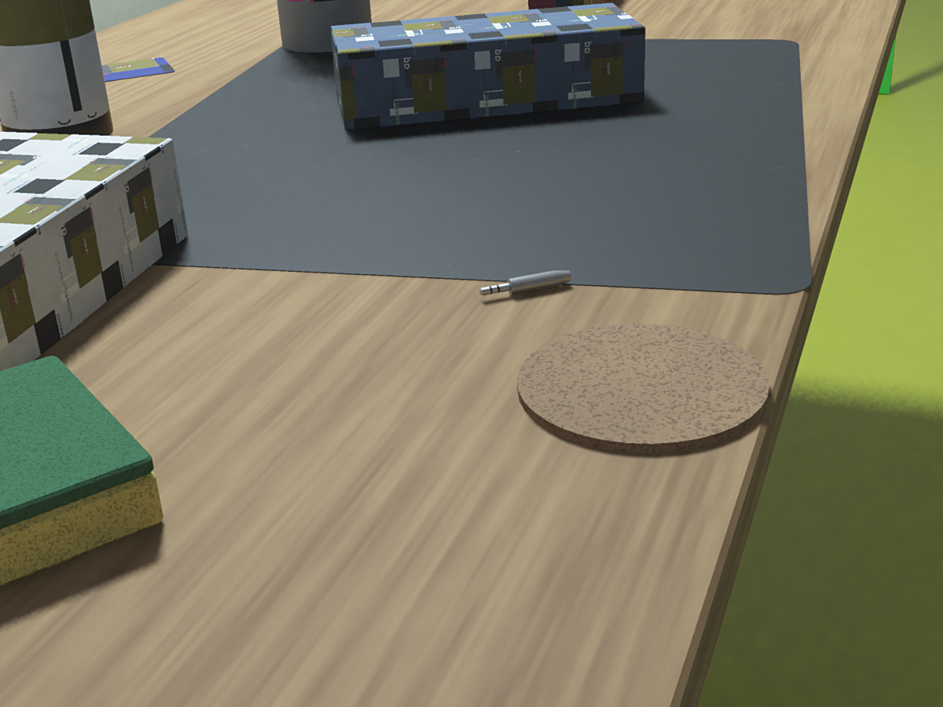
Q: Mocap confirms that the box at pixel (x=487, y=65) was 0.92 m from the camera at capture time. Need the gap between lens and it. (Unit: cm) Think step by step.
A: Depth ≈ 92.0 cm (given)
So the depth is 92.0 cm.
